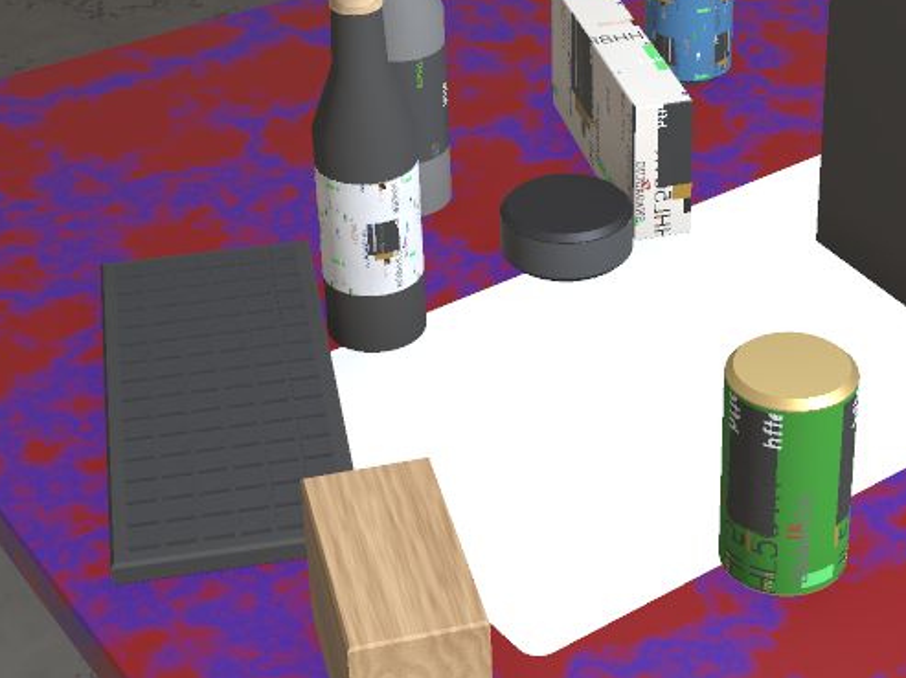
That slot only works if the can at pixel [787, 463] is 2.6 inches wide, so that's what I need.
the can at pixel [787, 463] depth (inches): 40.4
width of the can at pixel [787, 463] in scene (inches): 2.5
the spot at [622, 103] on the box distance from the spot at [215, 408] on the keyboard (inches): 13.2
